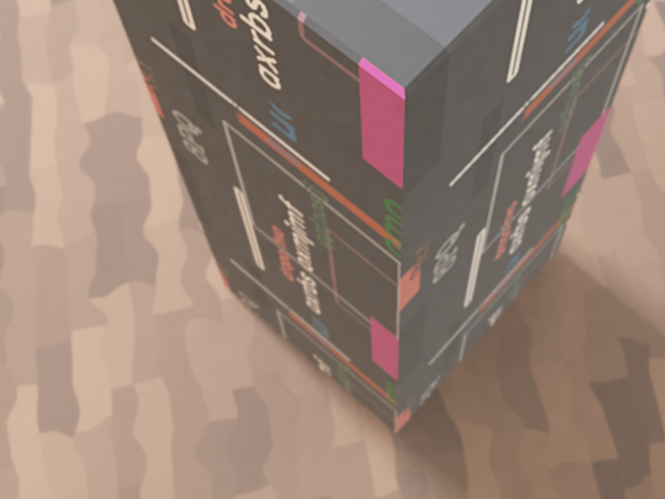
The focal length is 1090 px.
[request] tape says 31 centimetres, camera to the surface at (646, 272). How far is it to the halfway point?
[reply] 15.5 centimetres
